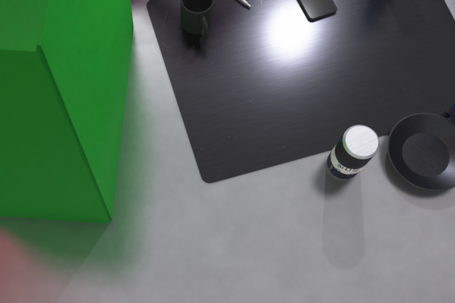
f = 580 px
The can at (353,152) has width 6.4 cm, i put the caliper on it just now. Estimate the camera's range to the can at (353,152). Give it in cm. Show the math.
Actual size = 6.4 cm (your figure)
Edges: (339, 140), (365, 164)
Size in the image = √((365 - 339)² + (164 - 140)²) = 35 px
Depth = focal length · actual size / size in the image = 580 · 6.4 / 35 = 106.1 cm
